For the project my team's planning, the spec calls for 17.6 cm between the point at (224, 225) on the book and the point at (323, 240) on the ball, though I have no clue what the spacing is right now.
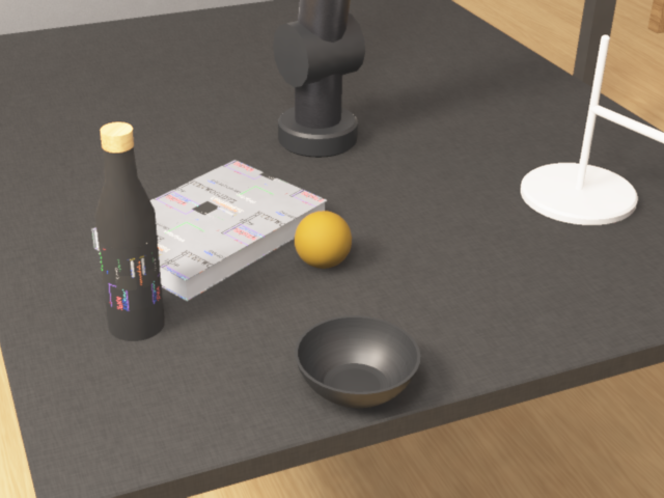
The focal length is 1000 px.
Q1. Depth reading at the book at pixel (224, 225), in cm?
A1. Its depth is about 119.2 cm.

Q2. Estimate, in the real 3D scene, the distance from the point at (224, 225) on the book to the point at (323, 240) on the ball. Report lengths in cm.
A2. The distance is about 13.7 cm.

